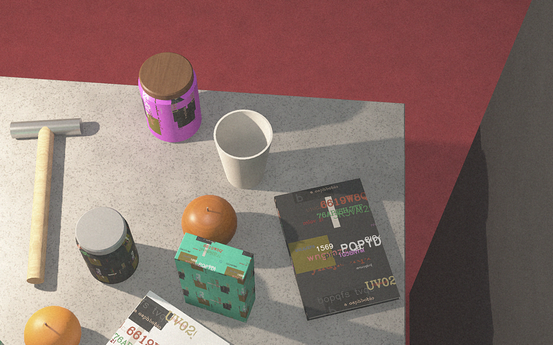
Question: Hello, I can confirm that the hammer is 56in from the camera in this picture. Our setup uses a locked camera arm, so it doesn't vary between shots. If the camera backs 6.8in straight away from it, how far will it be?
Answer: 62.8in

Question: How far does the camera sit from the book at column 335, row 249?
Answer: 54.4in

